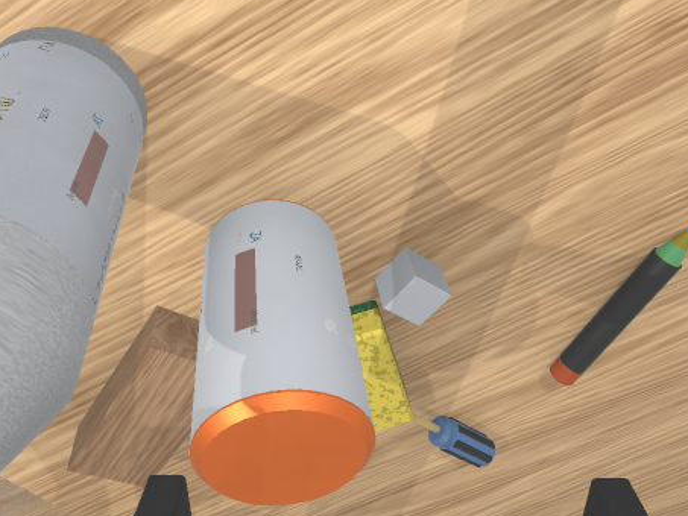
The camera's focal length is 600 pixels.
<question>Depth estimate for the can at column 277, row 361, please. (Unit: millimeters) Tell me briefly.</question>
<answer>Looks like 202 mm.</answer>
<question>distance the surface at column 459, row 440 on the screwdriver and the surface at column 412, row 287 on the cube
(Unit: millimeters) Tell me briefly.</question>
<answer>Estimated: 154 mm.</answer>
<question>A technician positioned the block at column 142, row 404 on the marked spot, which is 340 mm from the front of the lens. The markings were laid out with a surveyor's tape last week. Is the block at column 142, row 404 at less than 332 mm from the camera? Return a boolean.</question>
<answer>false</answer>
